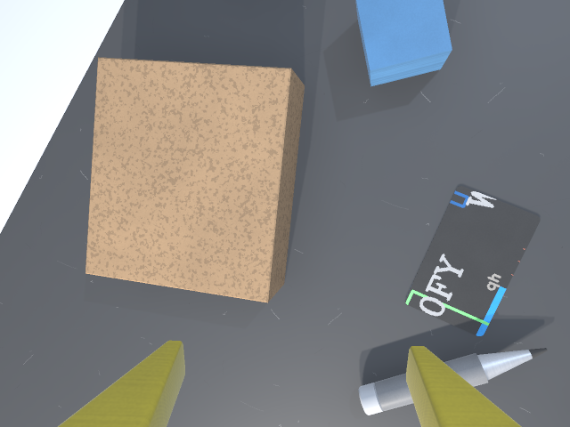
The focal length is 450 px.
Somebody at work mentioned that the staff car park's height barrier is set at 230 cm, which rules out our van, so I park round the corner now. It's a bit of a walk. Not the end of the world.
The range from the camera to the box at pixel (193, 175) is 26.9 cm.
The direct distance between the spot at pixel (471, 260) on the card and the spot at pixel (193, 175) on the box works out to 18.5 cm.
